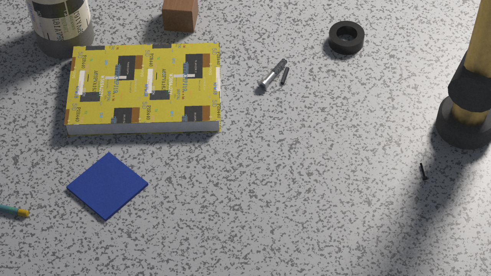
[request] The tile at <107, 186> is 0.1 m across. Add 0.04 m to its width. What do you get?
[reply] 0.14 m.
